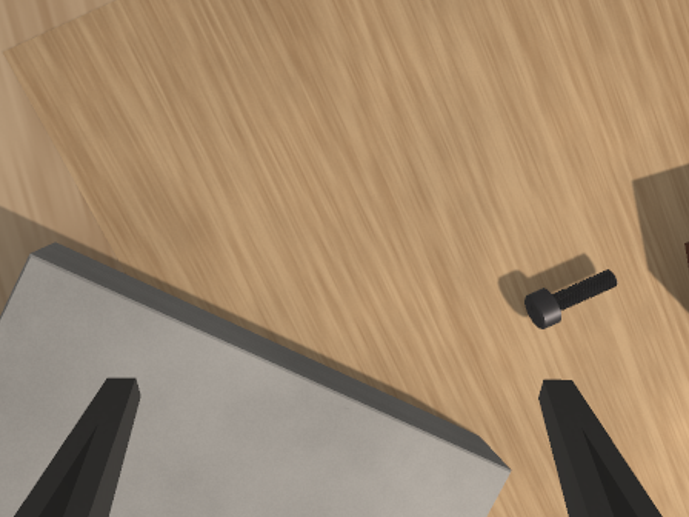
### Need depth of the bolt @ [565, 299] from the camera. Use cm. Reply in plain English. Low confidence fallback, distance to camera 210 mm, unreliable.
Roughly 27.2 cm.

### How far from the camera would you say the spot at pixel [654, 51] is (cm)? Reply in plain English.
The camera is 27.6 cm from the spot at pixel [654, 51].

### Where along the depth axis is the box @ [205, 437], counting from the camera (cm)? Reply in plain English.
Approximately 23 cm.

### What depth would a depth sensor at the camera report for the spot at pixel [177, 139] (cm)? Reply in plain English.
It's about 24.9 cm away.

